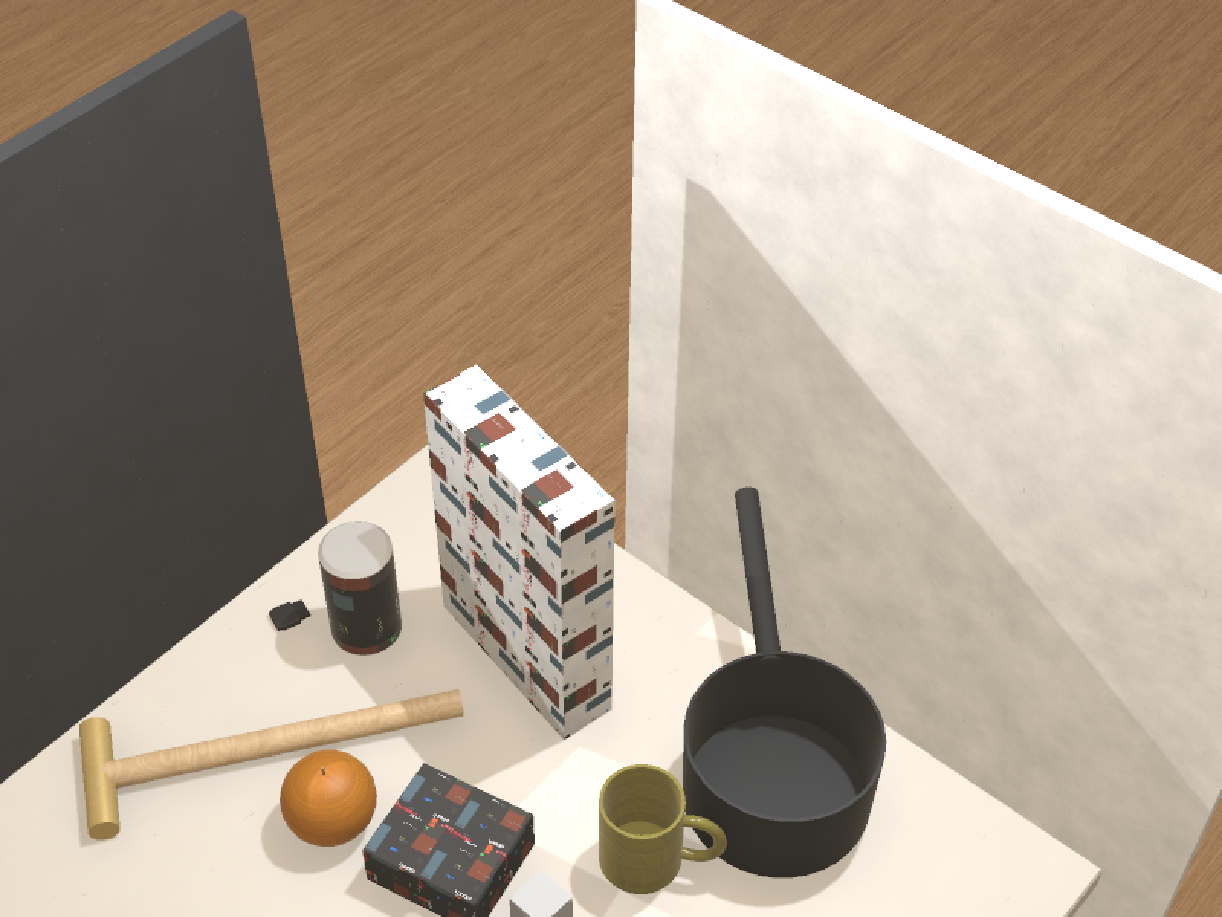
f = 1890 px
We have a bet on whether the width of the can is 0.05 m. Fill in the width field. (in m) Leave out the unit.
0.06
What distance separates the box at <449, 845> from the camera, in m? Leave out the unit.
1.57
